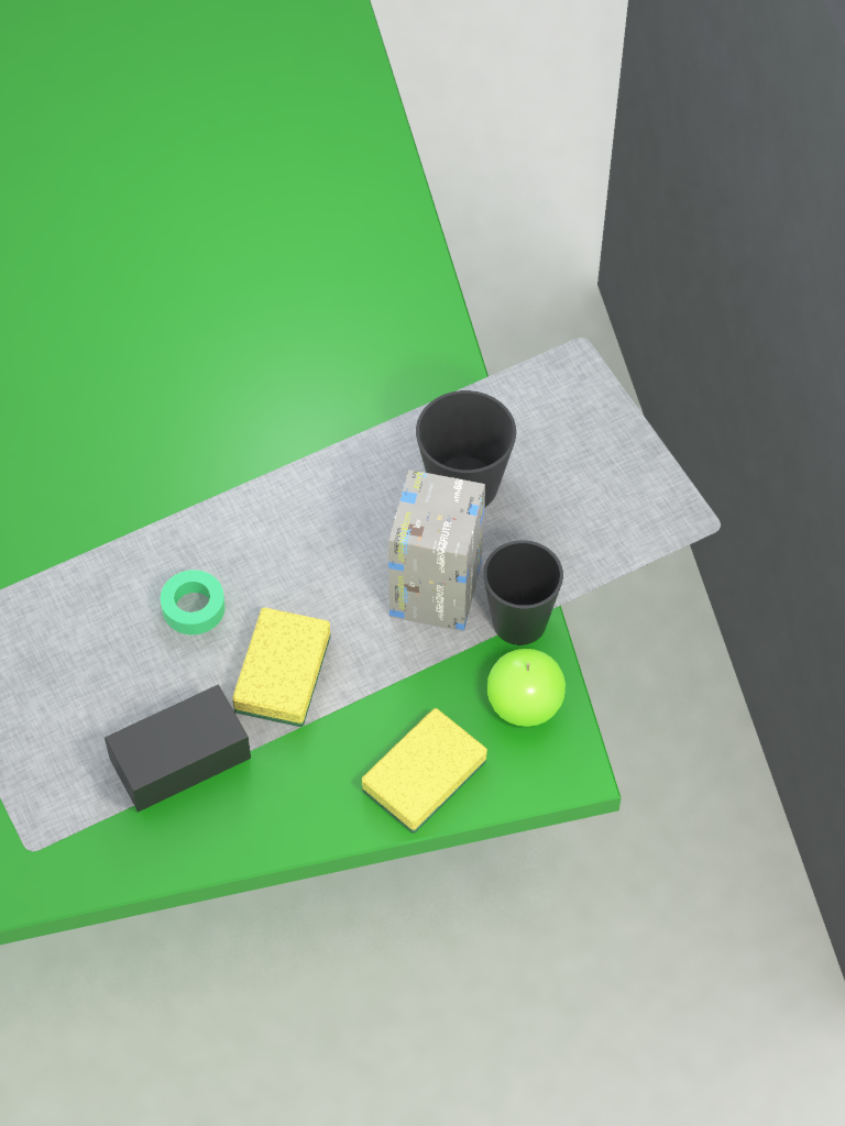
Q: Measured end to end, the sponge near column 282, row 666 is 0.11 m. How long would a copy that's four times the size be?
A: It works out to 0.44 m.
